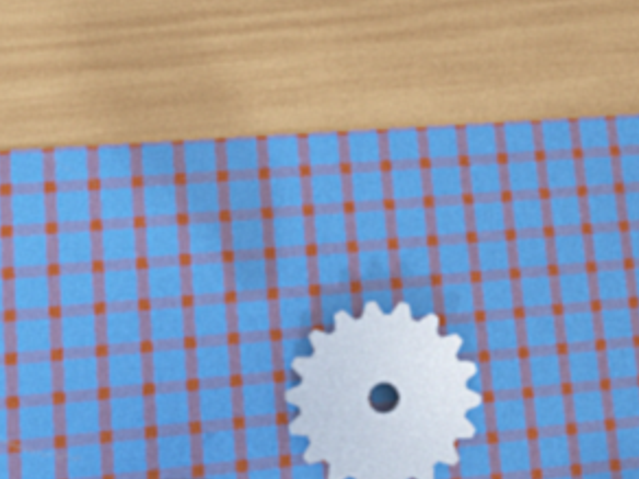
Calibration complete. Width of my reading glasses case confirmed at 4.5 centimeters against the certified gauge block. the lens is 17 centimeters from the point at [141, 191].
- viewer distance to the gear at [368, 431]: 14.9 centimeters.
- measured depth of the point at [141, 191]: 17 centimeters.
